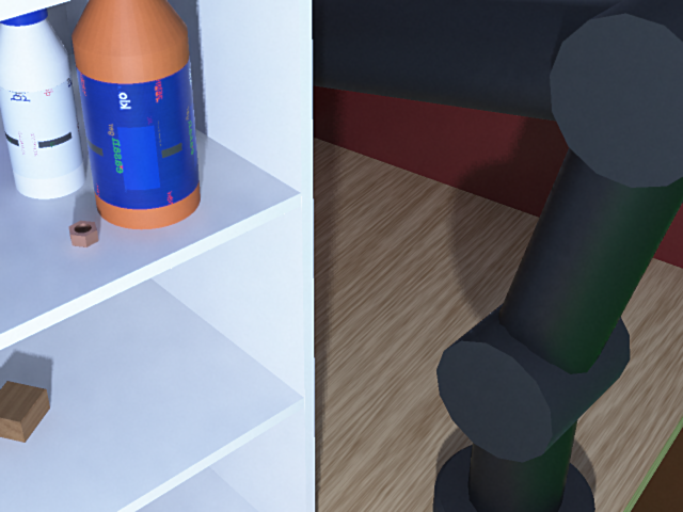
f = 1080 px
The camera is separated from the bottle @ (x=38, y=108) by 0.666 meters.
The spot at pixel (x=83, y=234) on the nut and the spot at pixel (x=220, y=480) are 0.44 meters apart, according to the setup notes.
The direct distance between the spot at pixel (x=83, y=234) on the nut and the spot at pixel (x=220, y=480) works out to 0.44 meters.
